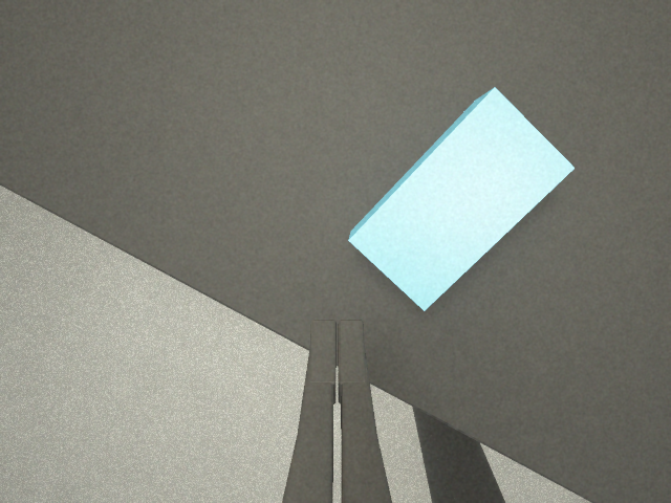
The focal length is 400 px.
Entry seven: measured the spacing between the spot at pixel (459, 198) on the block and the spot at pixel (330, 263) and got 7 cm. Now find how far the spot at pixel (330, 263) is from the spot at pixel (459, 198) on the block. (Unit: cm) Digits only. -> 7
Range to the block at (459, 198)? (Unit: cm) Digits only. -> 16
